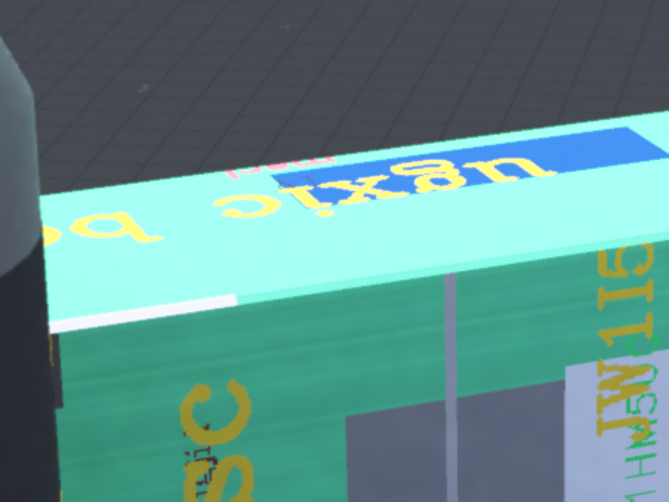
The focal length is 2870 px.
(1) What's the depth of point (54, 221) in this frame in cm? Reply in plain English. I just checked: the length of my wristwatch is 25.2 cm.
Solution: Around 36.1 cm.
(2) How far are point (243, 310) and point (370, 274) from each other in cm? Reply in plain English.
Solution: Approximately 1.6 cm.
